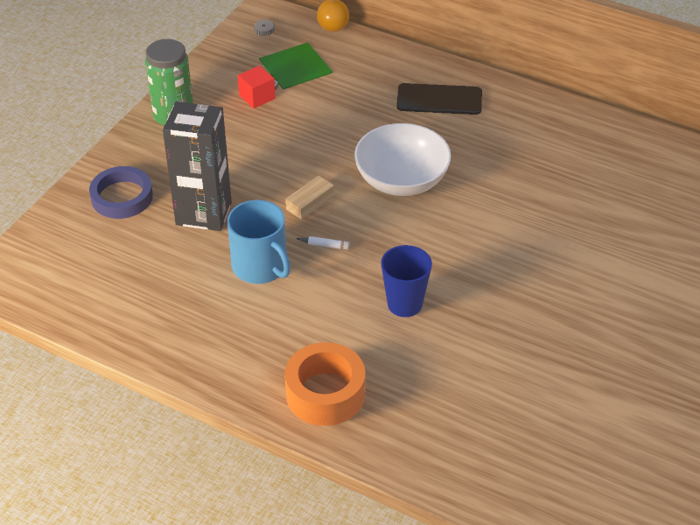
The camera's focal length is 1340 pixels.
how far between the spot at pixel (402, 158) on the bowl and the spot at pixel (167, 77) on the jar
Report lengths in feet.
1.4 feet
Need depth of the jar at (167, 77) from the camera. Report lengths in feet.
7.4 feet
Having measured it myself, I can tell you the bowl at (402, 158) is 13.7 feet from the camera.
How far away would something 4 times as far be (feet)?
54.8 feet
